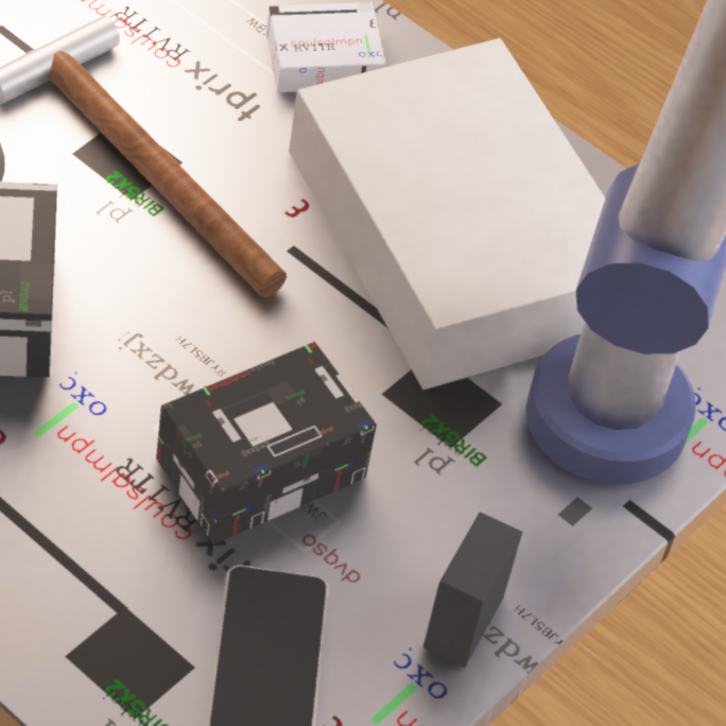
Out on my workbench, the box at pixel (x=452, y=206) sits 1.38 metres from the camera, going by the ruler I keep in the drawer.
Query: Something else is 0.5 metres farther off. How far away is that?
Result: 1.88 metres
